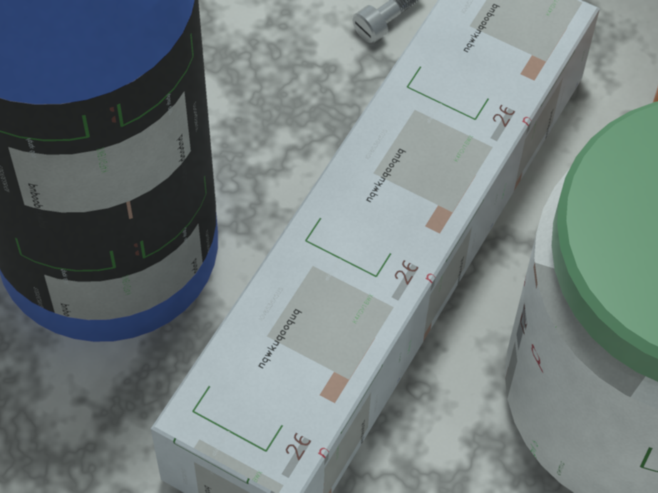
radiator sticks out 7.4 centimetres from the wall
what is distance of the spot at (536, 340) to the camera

44.7 centimetres

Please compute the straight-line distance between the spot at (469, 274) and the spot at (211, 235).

8 centimetres

